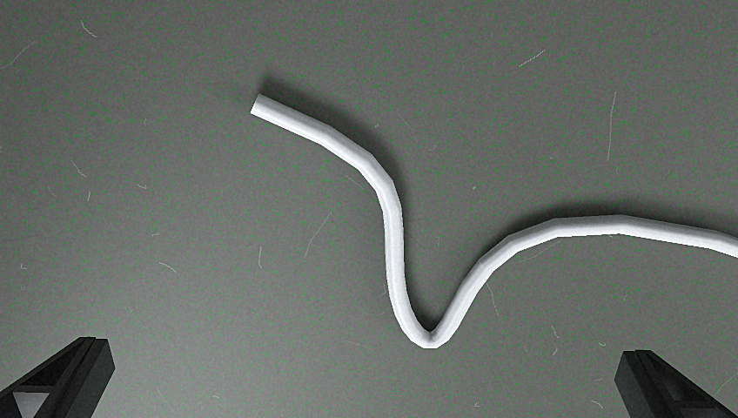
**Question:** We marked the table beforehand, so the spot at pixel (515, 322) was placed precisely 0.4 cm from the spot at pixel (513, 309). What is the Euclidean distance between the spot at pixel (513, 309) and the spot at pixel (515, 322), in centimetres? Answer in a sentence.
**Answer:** The segment joining the spot at pixel (513, 309) and the spot at pixel (515, 322) has a length of 0.4cm.

